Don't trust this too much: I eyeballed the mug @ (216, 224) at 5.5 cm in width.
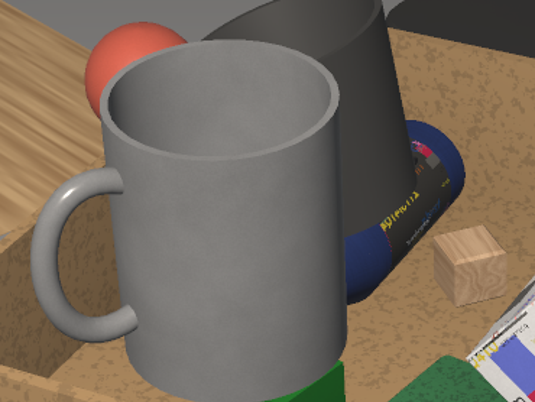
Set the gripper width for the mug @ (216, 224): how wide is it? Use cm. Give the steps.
Depth ≈ 80.9 cm
Opposite edges: (35, 228), (343, 218)
Apparent size = sqrt((343 - 35)^2 + (228 - 218)^2) = 308 px
Focal length ≈ 2210 px
Real size = depth * apparent size / focal length = 80.9 * 308 / 2210 = 11.3 cm
